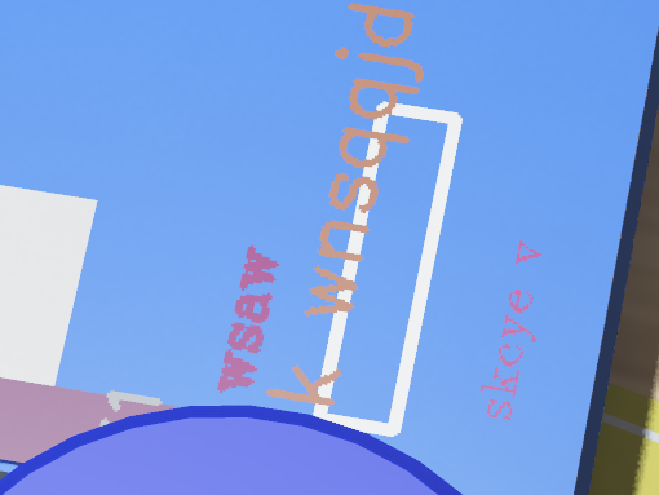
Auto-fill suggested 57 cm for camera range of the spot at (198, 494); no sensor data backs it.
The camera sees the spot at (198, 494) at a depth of 42 cm.
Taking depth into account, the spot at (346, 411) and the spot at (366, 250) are 2 cm apart.
